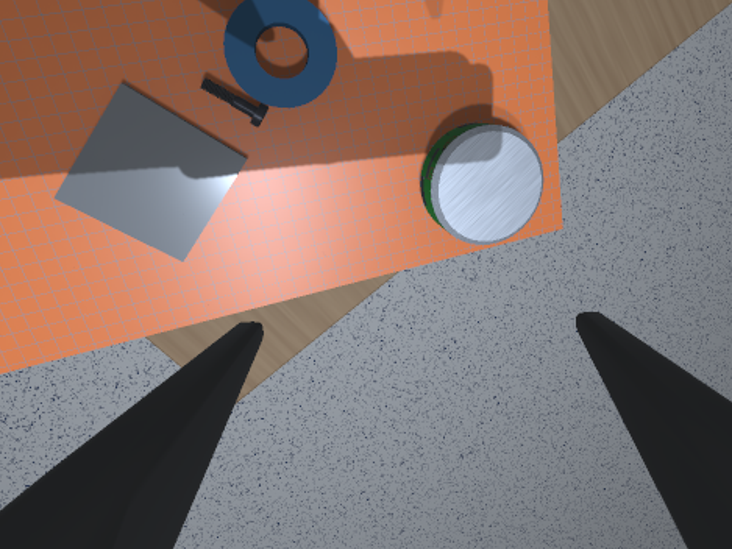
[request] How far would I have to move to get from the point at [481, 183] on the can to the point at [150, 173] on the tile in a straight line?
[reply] I'd say 21.4 centimeters.
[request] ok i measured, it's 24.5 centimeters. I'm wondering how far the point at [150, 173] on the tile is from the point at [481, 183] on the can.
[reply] 24.5 centimeters
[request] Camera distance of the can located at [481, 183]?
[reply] 36.9 centimeters from the camera.
